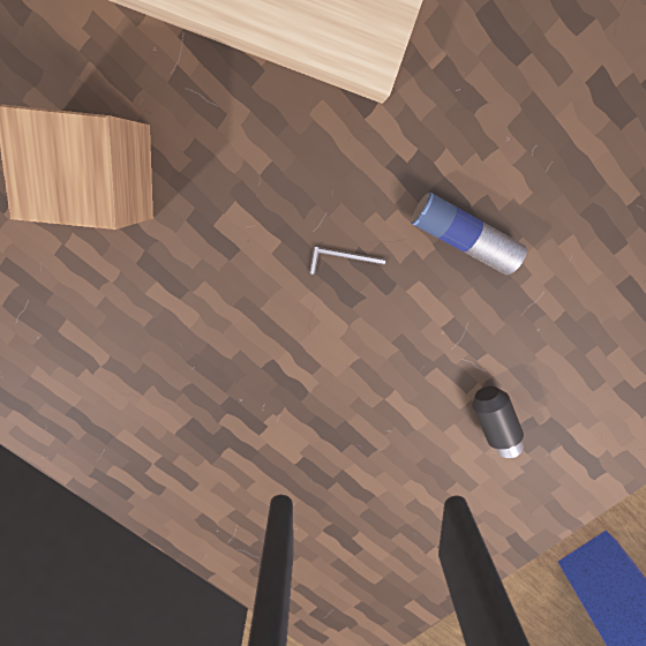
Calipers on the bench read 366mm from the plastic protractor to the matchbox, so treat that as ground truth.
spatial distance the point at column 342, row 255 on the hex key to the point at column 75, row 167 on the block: 154mm.
